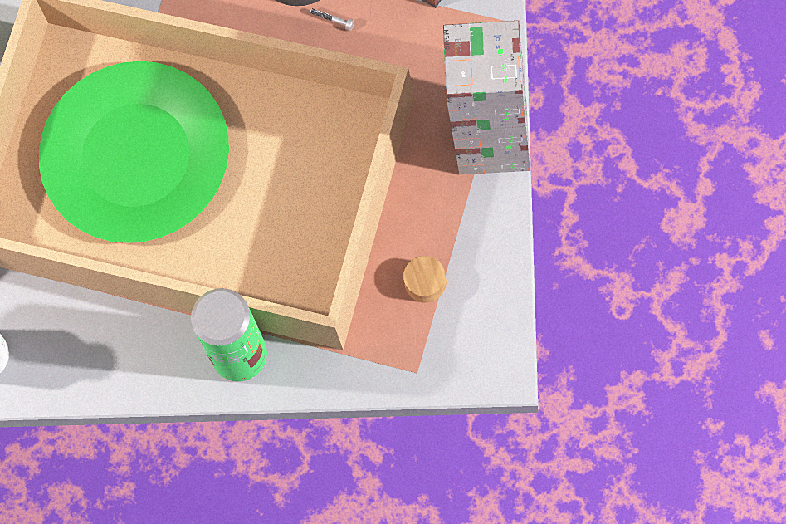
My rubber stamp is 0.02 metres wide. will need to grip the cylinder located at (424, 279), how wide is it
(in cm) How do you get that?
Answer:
Depth ≈ 250.9 cm
Edge pixels: (404, 284), (444, 274)
Size in the image = √((444 − 404)² + (284 − 274)²) = 41 px
Focal length ≈ 2700 px
True size = depth × size in the image / focal length = 250.9 × 41 / 2700 = 3.8 cm
